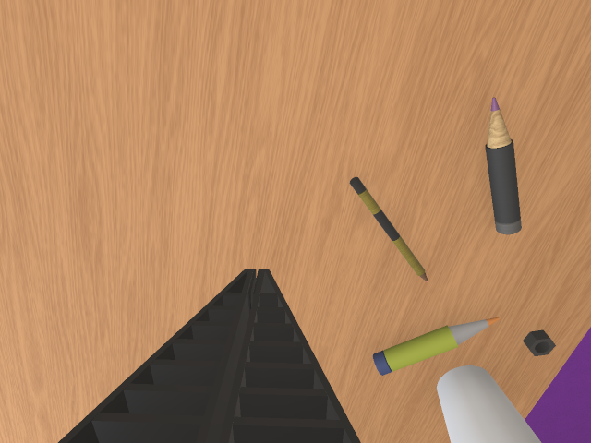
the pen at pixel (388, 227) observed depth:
27 cm.
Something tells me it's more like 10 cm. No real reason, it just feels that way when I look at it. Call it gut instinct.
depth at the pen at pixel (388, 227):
27 cm.
